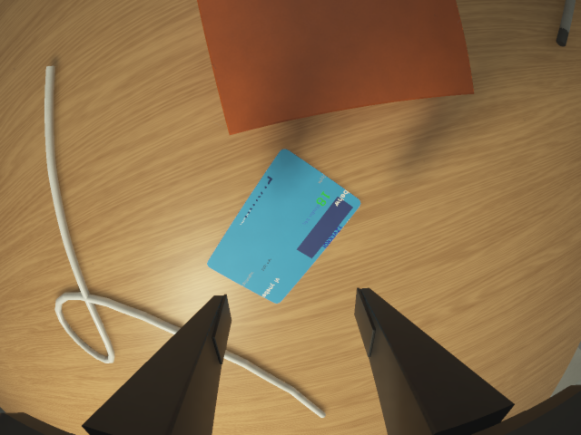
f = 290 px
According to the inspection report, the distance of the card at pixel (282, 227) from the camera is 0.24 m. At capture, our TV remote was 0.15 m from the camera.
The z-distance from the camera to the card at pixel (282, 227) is 0.24 m.
